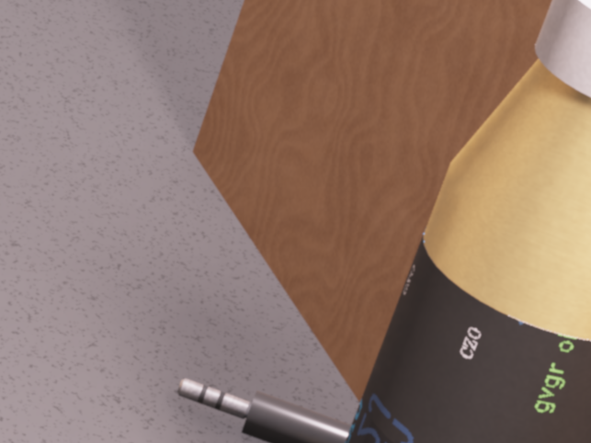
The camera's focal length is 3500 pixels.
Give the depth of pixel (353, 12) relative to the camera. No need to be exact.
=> 28 inches
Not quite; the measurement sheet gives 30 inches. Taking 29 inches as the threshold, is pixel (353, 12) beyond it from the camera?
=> yes
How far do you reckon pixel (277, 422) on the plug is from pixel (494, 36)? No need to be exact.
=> 4 inches
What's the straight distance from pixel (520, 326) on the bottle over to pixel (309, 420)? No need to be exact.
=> 4 inches
